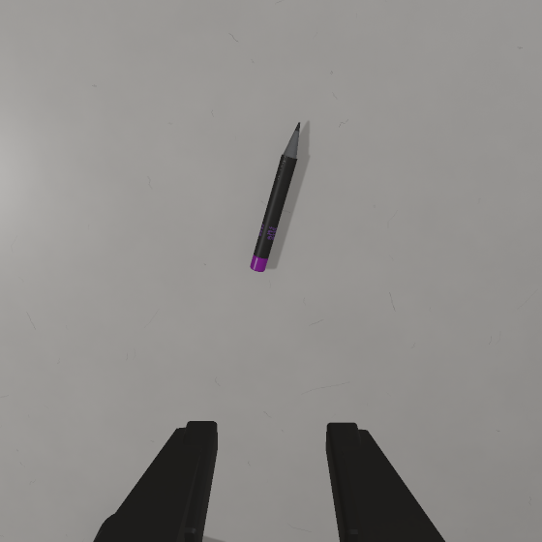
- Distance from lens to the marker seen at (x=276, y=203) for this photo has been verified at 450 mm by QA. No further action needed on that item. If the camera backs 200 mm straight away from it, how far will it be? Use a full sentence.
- Going by the figure you gave, it's 650 mm.
